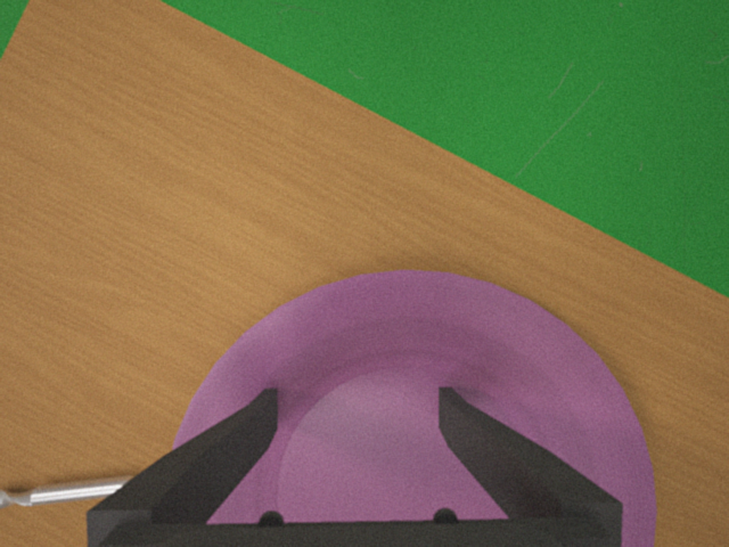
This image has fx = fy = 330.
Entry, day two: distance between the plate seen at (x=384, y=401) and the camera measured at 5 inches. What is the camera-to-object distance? 5 inches
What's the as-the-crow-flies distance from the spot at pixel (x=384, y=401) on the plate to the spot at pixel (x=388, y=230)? 2.6 inches
